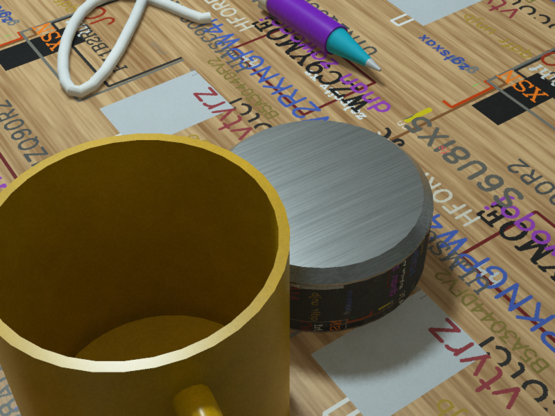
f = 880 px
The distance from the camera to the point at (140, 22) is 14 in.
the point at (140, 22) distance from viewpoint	14 in
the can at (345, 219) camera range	9 in
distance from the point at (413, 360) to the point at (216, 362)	4 in
